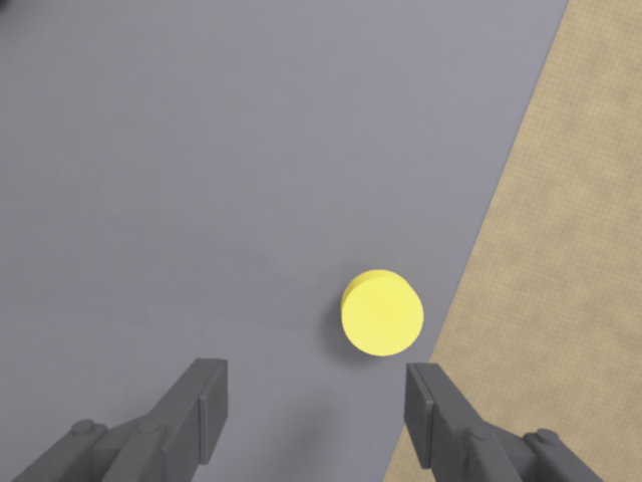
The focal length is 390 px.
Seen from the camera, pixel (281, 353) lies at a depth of 19.3 centimeters.
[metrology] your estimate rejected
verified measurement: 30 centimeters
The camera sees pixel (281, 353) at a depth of 30 centimeters.
